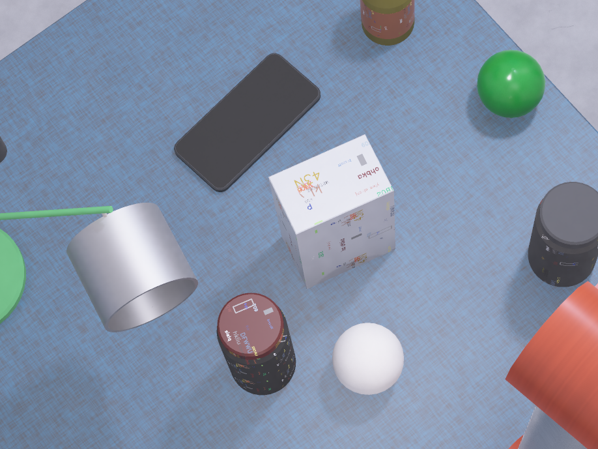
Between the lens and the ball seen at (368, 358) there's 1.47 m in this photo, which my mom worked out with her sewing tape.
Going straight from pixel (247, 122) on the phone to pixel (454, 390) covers 0.34 m.
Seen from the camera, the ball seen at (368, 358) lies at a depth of 1.47 m.
